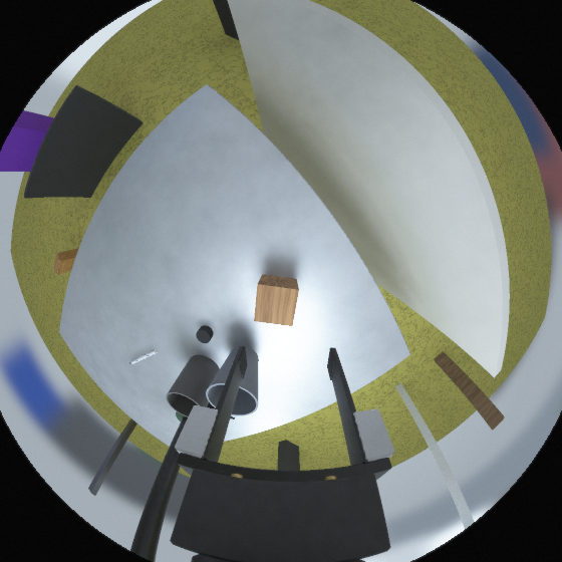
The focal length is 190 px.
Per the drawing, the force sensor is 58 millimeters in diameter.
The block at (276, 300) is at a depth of 251 millimeters.
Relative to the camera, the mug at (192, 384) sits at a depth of 267 millimeters.
